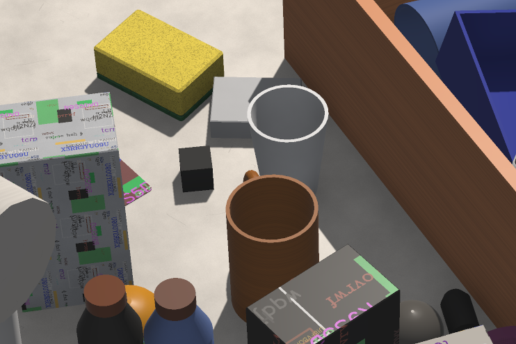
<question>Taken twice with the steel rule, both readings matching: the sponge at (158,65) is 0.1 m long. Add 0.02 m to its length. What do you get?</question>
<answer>0.12 m</answer>
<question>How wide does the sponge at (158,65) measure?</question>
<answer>0.07 m</answer>
